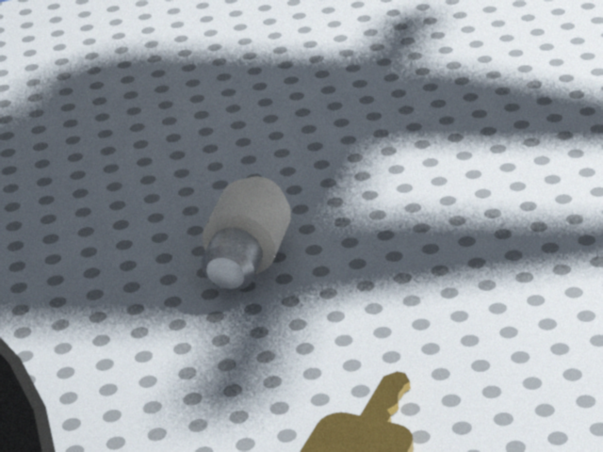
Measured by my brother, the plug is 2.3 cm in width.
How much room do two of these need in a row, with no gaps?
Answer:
4.6 cm
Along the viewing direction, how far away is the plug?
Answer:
approximately 51.6 cm
